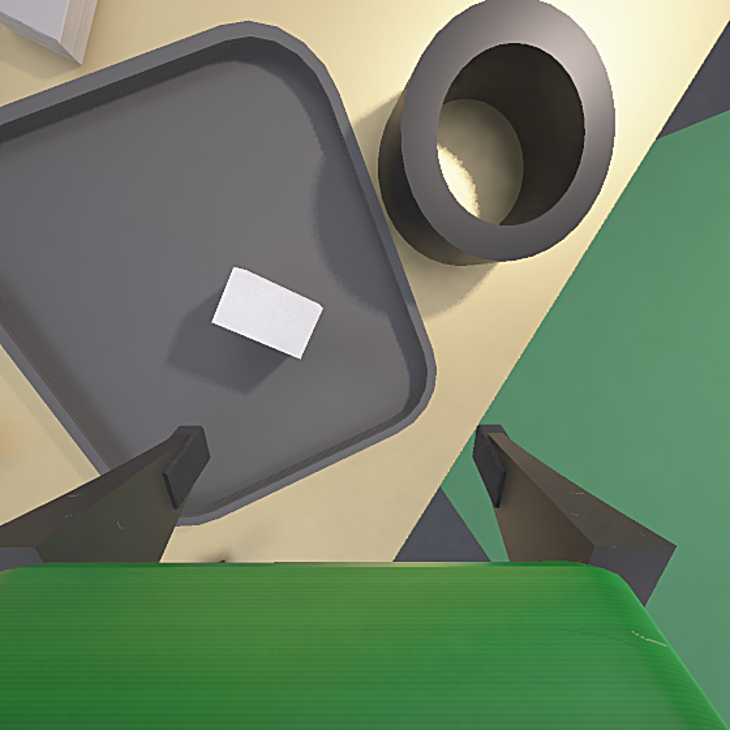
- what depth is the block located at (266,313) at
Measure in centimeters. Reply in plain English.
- Estimated at 16.7 centimetres.
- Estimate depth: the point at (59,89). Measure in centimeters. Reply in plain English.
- Around 15.3 centimetres.
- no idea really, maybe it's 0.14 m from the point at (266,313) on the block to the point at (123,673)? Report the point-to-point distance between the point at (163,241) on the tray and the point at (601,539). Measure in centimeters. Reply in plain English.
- 21.8 centimetres or so.
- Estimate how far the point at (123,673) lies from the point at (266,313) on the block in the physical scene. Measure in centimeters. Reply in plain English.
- ~14.3 centimetres
